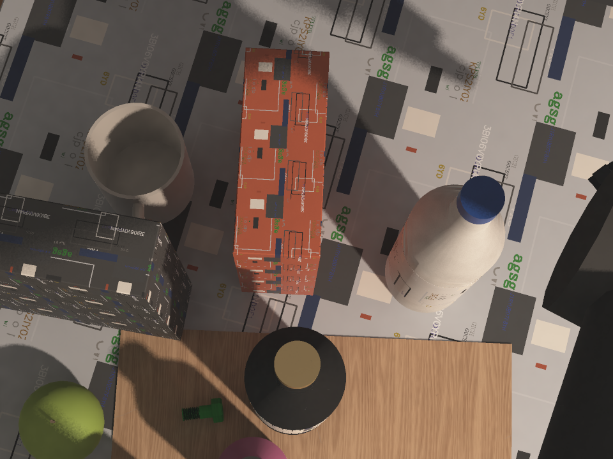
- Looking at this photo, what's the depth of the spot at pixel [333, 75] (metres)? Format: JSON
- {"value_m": 1.071}
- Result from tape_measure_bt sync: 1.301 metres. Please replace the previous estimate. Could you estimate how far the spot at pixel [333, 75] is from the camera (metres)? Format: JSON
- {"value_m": 1.301}
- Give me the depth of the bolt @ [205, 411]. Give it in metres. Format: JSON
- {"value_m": 1.197}
